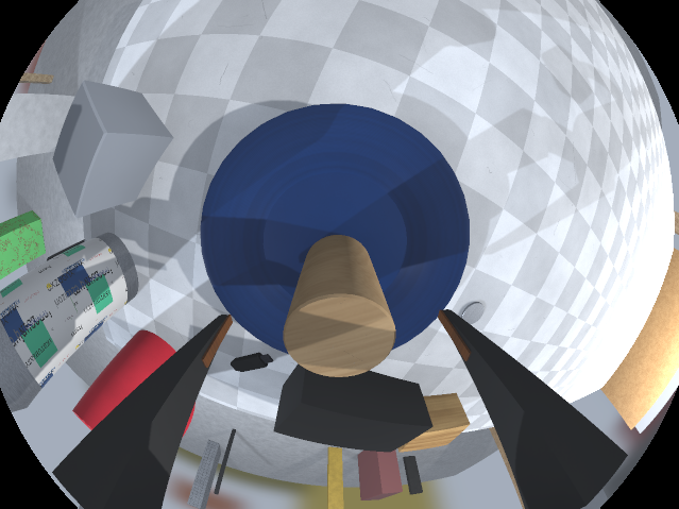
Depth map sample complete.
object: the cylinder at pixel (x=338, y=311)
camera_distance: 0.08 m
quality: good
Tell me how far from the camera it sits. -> 0.08 m
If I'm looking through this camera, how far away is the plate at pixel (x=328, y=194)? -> 0.141 m
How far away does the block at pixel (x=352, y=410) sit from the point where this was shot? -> 0.15 m
